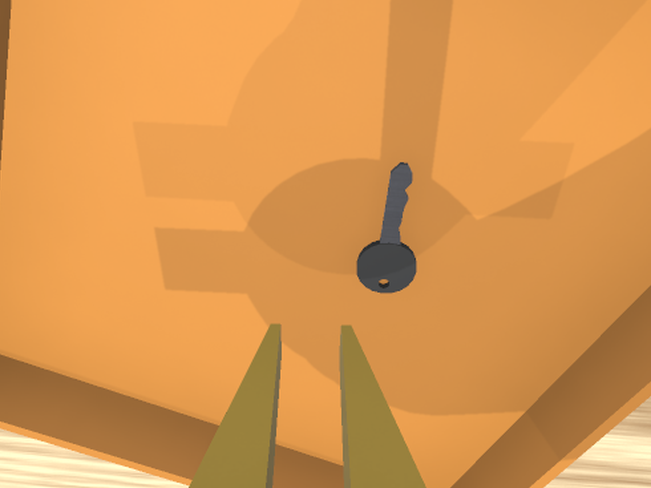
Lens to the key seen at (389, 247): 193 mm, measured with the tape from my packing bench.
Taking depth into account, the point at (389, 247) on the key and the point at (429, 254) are 15 mm apart.
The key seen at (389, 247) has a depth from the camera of 193 mm.
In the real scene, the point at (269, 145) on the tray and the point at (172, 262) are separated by 61 mm, point to point.
